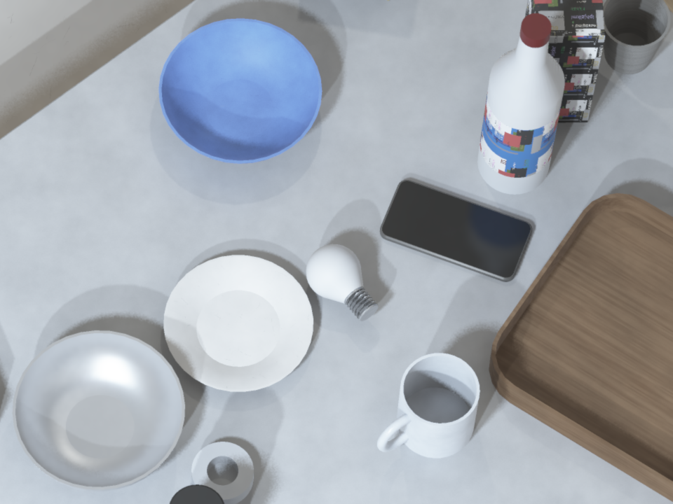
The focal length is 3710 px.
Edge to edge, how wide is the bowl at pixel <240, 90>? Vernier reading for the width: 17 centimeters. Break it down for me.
Physical size ~ 17.0 cm (given)
No estimate is needed, so the answer is 17.0 cm.
